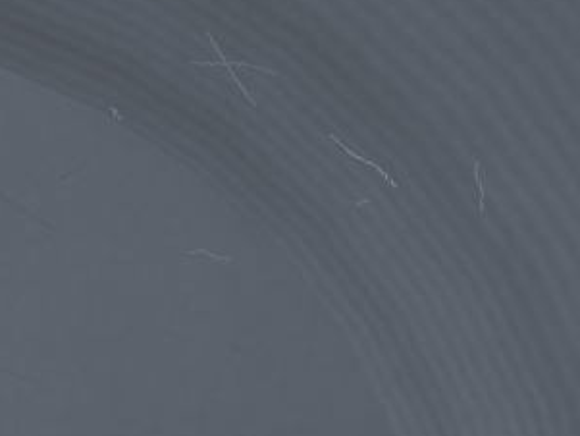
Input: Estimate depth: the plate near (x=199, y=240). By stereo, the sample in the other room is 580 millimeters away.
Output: Somewhere near 110 millimeters.
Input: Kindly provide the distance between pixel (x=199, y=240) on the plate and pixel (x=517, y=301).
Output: 25 millimeters
